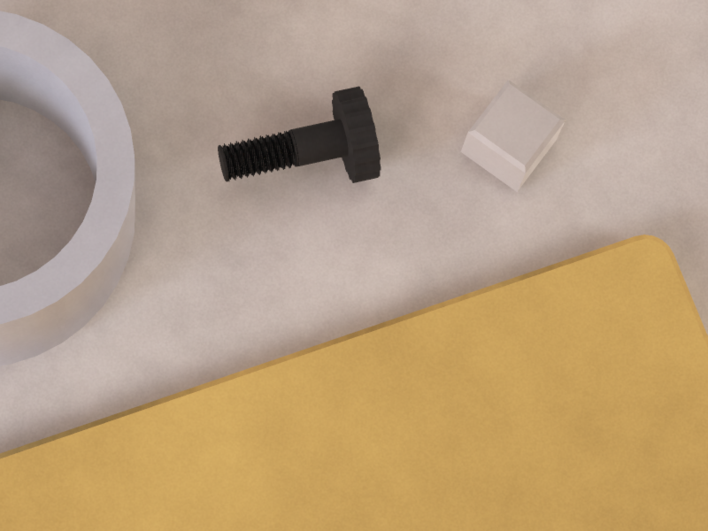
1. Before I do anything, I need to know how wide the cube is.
Approximately 2.3 centimeters.
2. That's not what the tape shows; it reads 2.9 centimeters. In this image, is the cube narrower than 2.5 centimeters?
No.
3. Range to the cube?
Approximately 103.6 centimeters.
